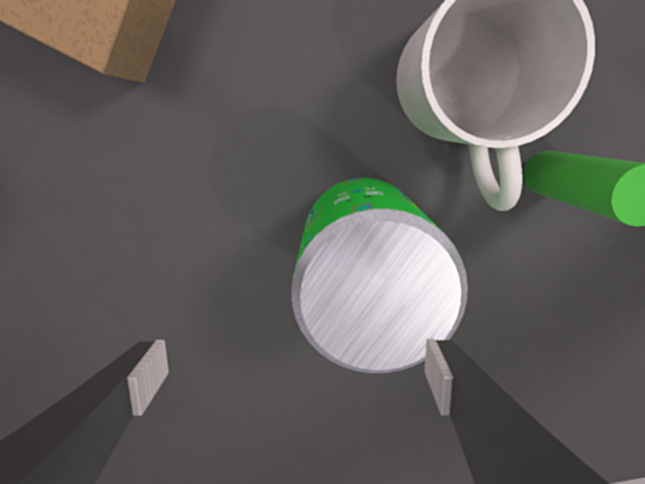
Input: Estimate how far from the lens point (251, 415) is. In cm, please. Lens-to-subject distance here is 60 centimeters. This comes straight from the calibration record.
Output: 60
